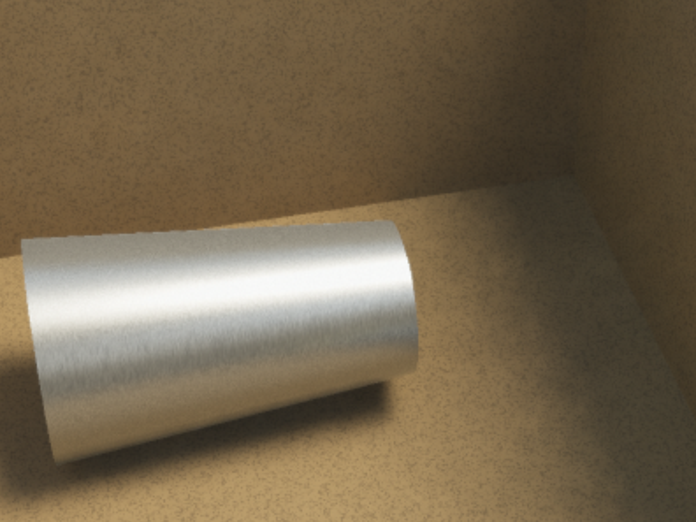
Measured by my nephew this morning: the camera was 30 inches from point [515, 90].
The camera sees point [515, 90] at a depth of 30 inches.
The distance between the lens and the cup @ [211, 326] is 25 inches.
